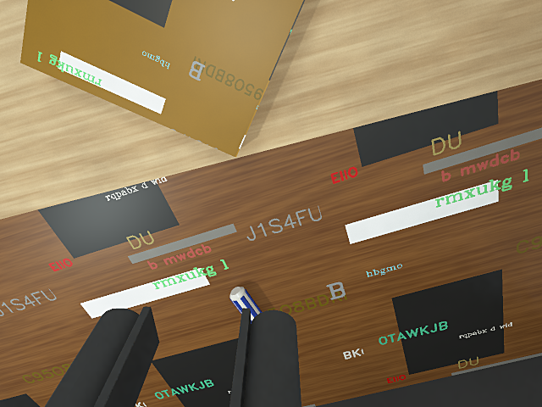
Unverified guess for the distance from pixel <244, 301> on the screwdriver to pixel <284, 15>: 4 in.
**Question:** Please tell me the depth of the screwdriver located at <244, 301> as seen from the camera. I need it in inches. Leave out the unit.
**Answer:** 13

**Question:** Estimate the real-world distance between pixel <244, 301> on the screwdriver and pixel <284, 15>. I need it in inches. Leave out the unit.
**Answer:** 10

